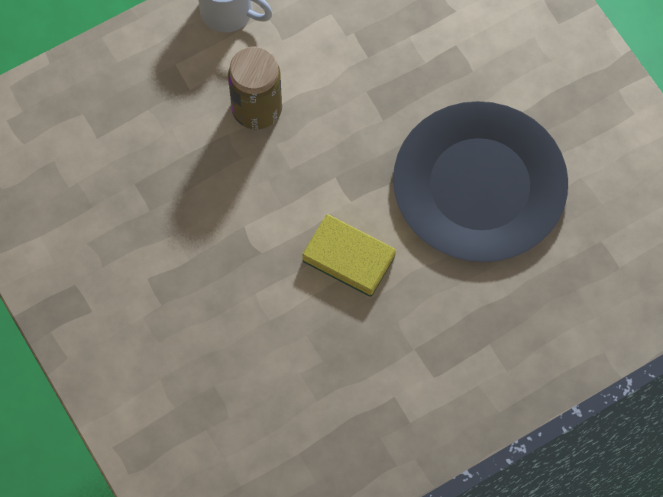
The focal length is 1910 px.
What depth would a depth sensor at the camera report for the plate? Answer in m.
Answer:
2.53 meters
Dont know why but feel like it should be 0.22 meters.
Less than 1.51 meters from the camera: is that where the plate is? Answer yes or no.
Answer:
no
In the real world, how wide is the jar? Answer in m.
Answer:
0.07 meters
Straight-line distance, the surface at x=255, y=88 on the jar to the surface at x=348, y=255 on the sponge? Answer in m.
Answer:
0.25 meters
